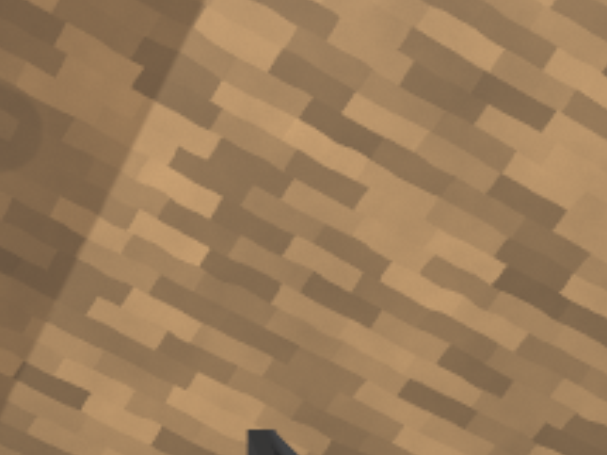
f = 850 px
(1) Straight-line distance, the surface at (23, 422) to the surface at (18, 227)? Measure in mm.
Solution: Close to 94 millimeters.
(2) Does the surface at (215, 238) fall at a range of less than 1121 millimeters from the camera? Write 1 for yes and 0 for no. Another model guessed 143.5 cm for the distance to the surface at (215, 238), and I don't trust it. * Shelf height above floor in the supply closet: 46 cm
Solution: 1.
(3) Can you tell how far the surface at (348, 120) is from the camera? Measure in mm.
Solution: Maybe 363 millimeters.
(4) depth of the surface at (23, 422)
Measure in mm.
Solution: That's 373 millimeters.
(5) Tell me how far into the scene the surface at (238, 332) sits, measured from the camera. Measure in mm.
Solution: The surface at (238, 332) sits about 384 millimeters away.
